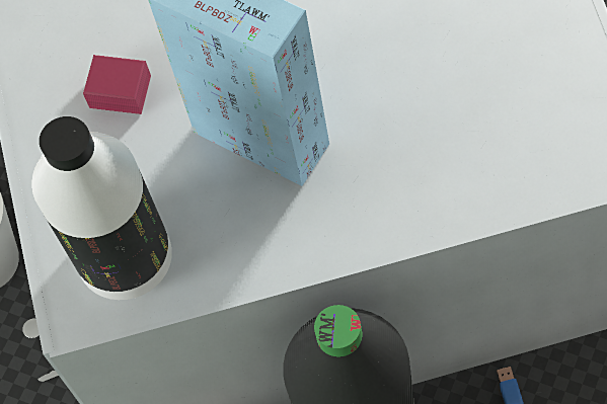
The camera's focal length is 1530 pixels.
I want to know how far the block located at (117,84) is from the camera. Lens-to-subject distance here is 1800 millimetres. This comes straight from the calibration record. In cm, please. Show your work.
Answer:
Depth ≈ 180.0 cm (from the question)
Answer: 180.0 cm
